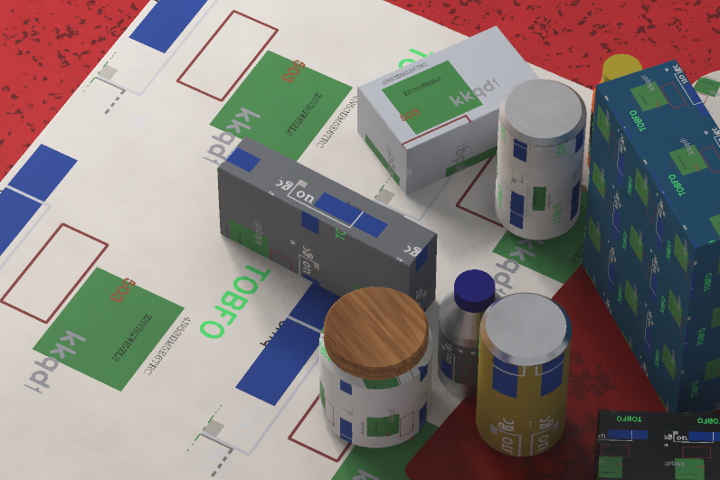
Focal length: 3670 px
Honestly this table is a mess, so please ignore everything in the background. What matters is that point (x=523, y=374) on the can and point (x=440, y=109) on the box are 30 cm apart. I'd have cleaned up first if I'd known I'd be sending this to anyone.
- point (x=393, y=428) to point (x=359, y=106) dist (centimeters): 30
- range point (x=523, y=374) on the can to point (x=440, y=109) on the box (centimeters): 30
